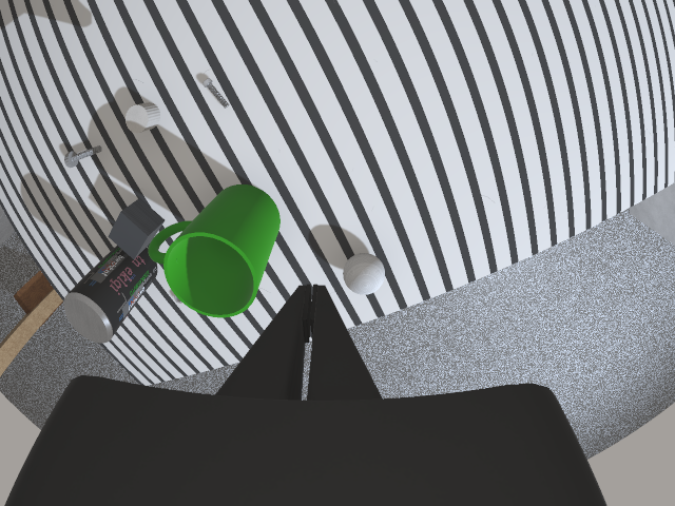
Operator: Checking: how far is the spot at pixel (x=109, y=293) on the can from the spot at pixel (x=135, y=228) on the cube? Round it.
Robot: About 7 cm
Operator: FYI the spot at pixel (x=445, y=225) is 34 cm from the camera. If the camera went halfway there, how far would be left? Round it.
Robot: 17 cm
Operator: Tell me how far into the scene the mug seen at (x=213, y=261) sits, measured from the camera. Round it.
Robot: About 31 cm
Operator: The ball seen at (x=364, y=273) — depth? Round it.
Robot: About 32 cm
